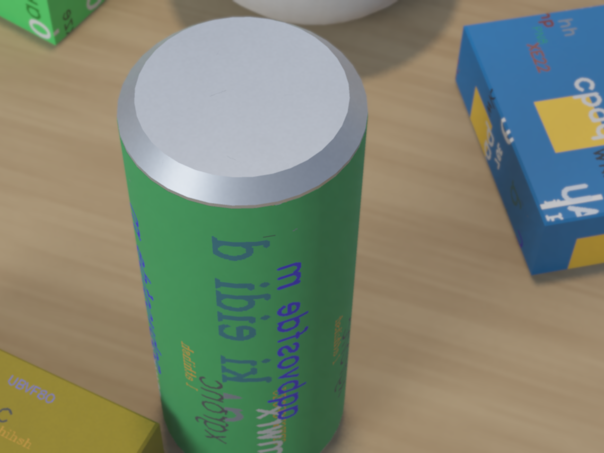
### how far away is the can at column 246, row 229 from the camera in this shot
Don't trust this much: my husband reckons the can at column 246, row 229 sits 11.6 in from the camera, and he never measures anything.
about 10.4 in

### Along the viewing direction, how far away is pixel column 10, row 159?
about 16.9 in

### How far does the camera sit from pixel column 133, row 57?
about 18.1 in

